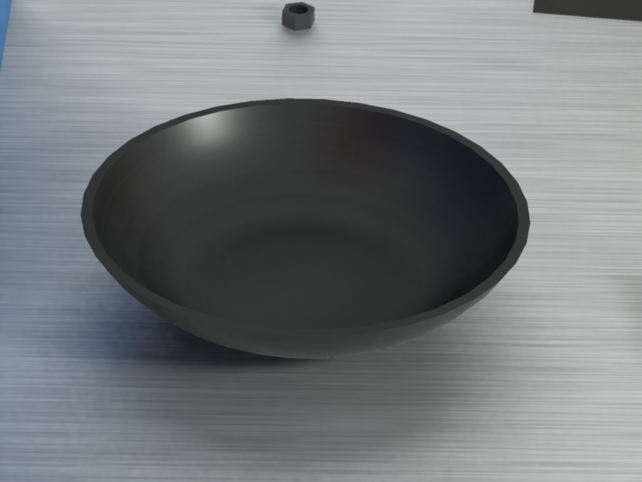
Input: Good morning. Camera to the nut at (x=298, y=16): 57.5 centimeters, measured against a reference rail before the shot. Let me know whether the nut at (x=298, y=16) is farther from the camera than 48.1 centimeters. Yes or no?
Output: yes
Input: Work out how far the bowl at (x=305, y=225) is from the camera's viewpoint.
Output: roughly 49.9 centimeters
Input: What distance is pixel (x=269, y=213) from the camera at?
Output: roughly 50.2 centimeters
